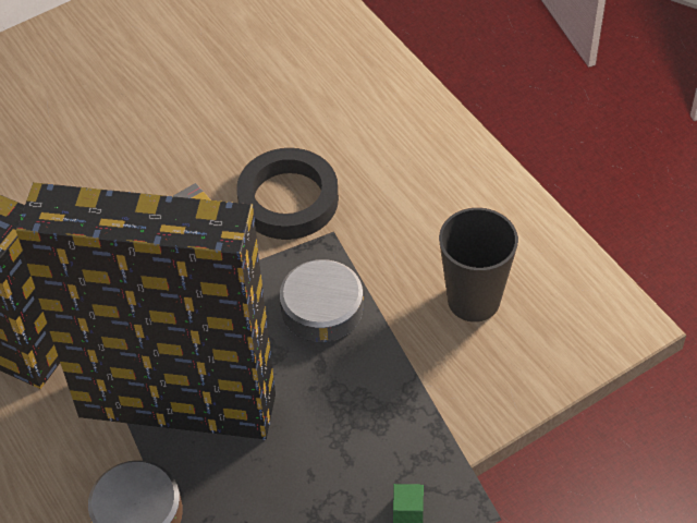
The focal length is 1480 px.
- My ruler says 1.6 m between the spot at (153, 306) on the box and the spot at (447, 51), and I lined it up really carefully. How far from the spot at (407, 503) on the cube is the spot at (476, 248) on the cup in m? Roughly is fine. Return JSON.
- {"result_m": 0.3}
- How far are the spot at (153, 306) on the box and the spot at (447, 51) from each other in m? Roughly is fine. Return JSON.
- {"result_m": 1.6}
